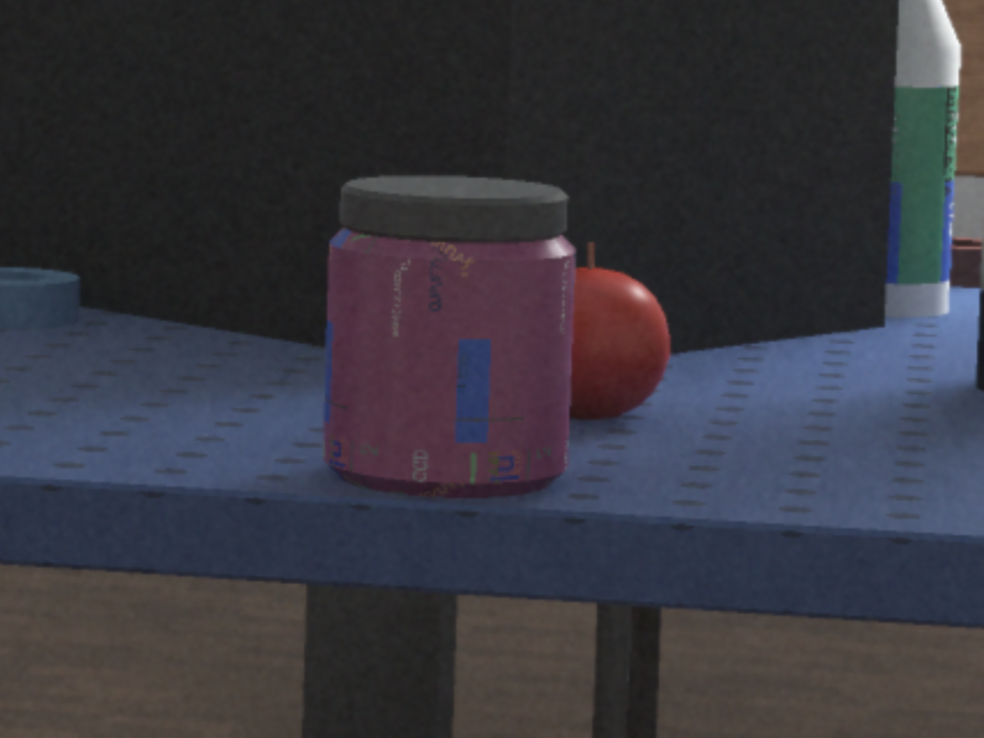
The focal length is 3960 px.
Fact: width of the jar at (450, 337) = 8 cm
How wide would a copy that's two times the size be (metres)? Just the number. 0.16
